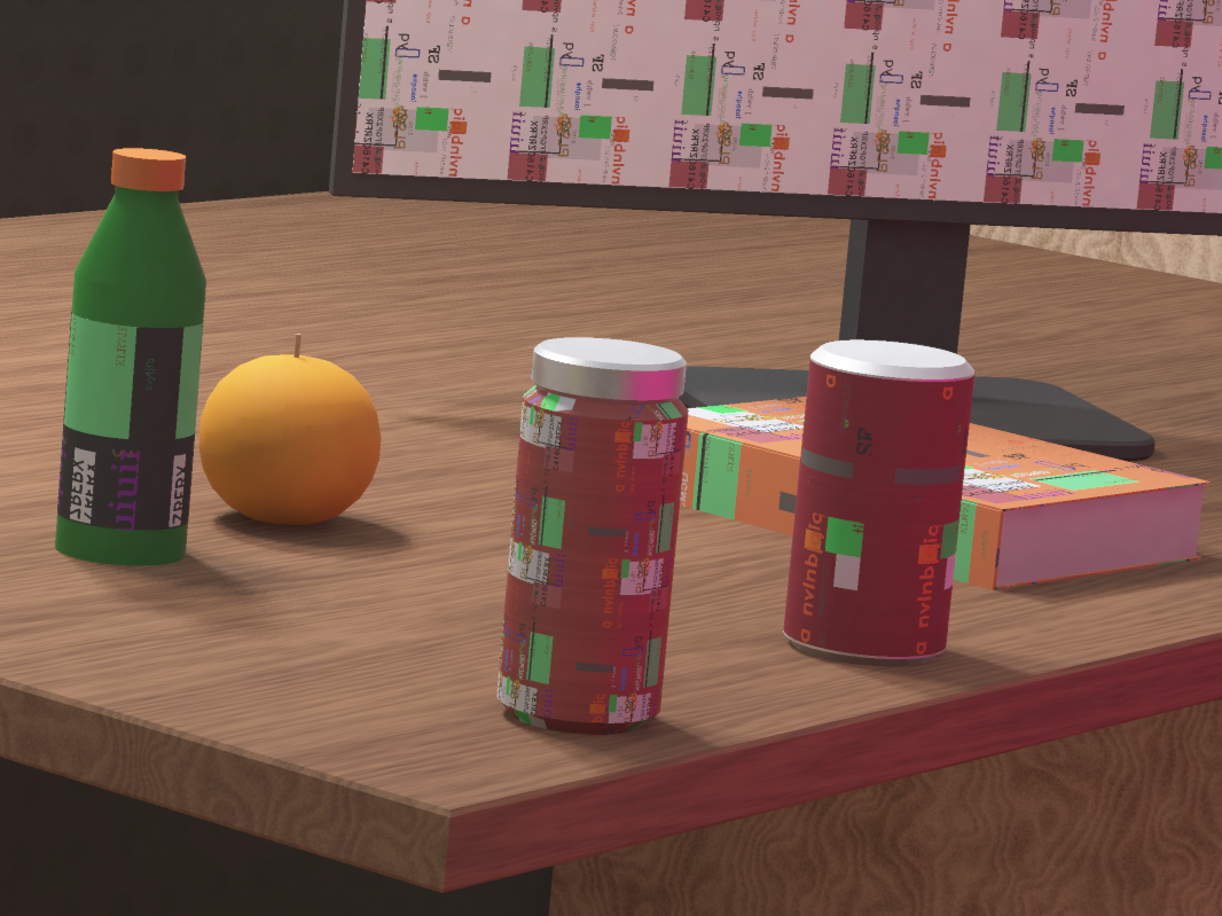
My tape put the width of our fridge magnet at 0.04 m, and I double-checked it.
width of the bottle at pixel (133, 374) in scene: 0.05 m
